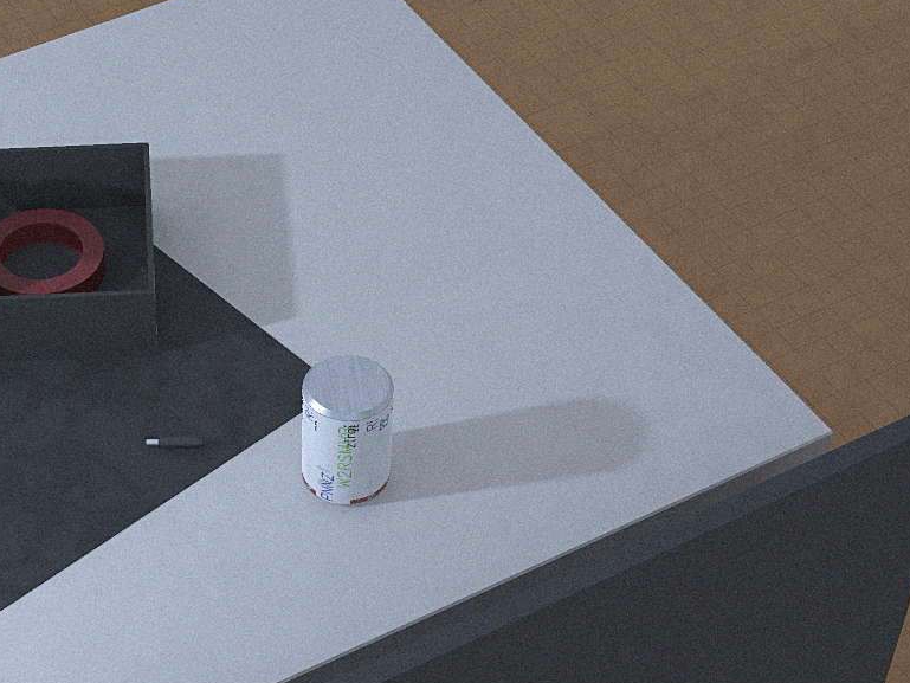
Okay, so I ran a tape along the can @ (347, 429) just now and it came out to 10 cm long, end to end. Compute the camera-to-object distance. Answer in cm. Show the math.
True span ≈ 10.0 cm (as stated)
Endpoints: (347, 355), (347, 504)
Span in pixels = 504 − 355 = 149 px
Focal length ≈ 2380 px
Distance = focal length × true span ÷ span in pixels = 2380 × 10.0 ÷ 149 = 159.7 cm
